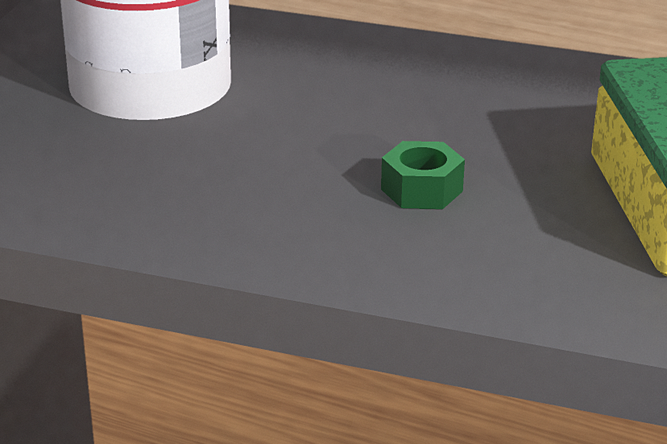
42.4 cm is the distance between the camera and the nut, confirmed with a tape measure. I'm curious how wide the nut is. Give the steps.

Distance from the camera = 42.4 cm (from the question)
Edge pixels: (381, 174), (463, 176)
Apparent size = √((463 − 381)² + (176 − 174)²) = 82 px
Focal length ≈ 1590 px
True size = distance from the camera × apparent size / focal length = 42.4 × 82 / 1590 = 2.2 cm
